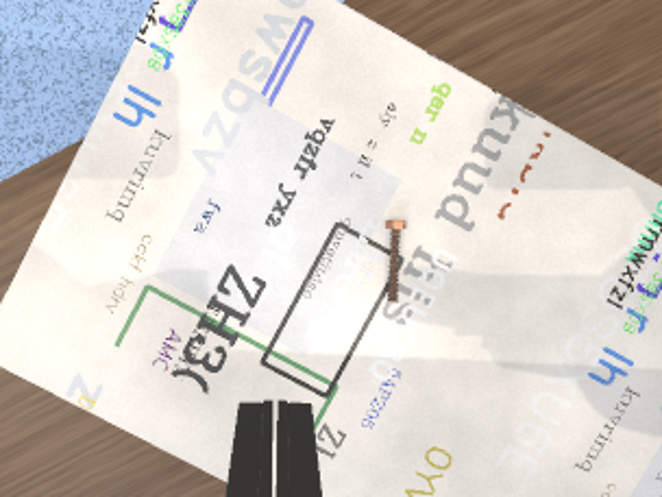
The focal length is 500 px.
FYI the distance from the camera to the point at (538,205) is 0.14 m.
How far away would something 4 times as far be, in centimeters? 56 cm.
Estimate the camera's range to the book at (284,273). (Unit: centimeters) Approximately 13.1 cm.
